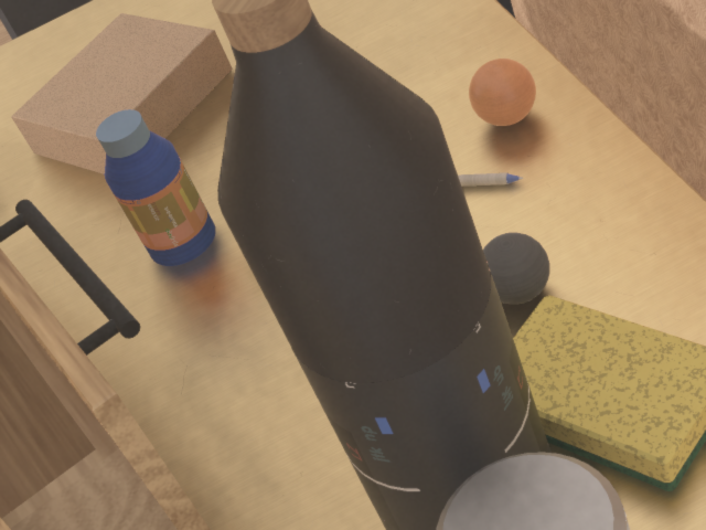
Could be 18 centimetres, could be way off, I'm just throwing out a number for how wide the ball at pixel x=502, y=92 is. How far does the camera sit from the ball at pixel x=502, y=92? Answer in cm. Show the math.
Physical span ≈ 4.1 cm
Edges: (469, 92), (535, 92)
Span in pixels = 535 - 469 = 66 px
Focal length ≈ 1280 px
Distance from the camera = focal length · physical span / span in pixels = 1280 · 4.1 / 66 = 79.5 cm
